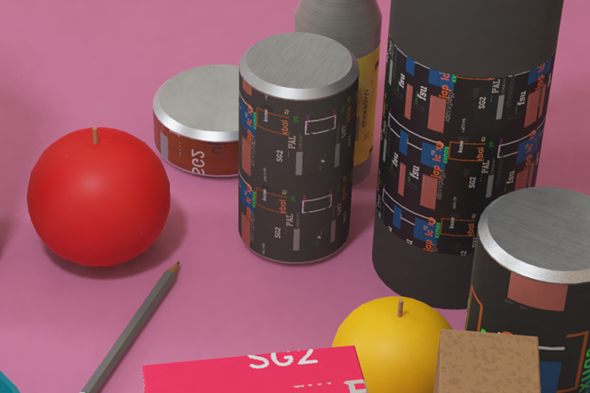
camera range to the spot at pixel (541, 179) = 94.2 cm.
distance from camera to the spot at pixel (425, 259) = 82.4 cm.
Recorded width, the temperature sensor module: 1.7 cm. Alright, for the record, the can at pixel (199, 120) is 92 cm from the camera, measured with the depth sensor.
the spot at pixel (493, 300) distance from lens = 72.4 cm.
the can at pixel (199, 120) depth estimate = 92 cm.
